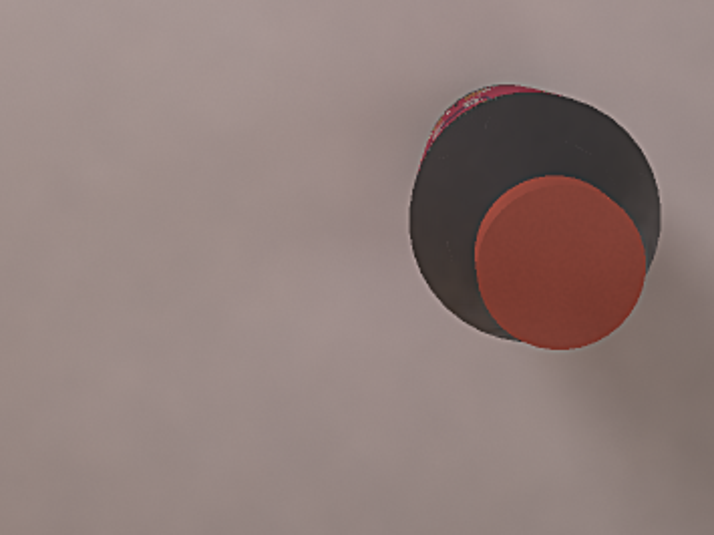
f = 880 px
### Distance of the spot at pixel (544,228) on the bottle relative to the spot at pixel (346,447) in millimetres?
About 206mm

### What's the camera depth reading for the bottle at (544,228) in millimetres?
About 152mm

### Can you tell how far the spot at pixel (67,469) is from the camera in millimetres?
About 353mm

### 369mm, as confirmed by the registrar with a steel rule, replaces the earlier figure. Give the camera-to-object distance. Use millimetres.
369mm

